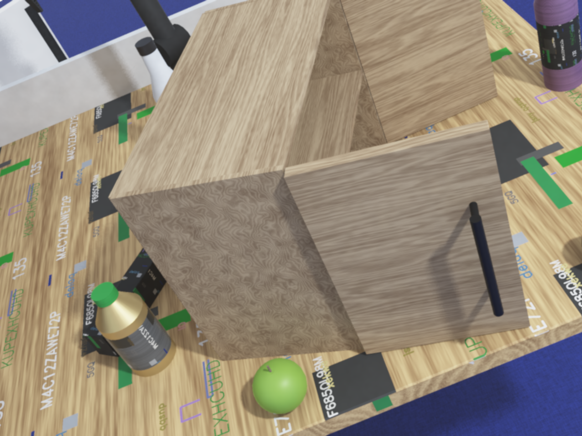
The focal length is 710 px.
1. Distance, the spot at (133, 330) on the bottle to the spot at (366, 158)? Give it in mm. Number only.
409
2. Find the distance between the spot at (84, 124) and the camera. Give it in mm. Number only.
1545
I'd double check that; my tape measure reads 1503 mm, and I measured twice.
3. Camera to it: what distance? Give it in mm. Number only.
1503
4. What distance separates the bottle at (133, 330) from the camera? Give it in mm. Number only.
865
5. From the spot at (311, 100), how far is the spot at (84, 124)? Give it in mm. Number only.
690
